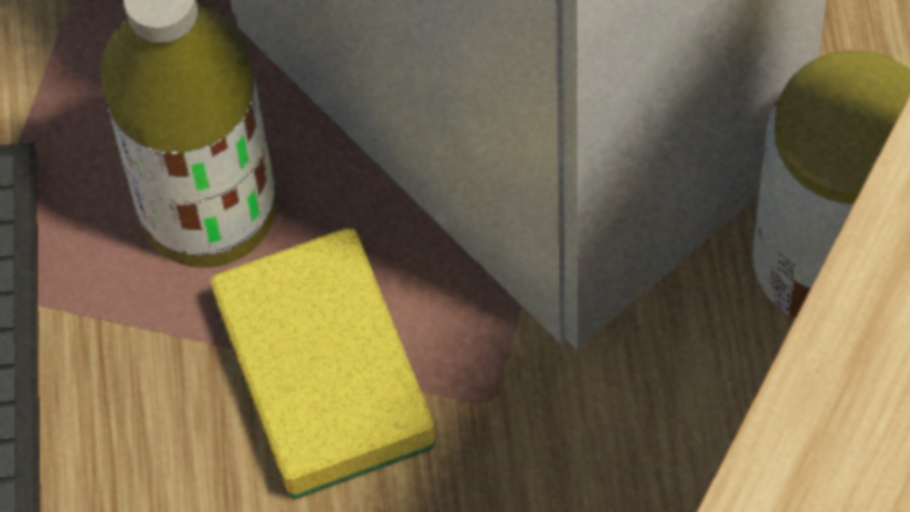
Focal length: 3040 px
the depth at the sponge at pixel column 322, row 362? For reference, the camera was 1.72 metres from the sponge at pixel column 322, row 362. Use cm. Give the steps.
Depth ≈ 172.0 cm (your figure)
There's nothing to calculate: the depth is 172.0 cm.
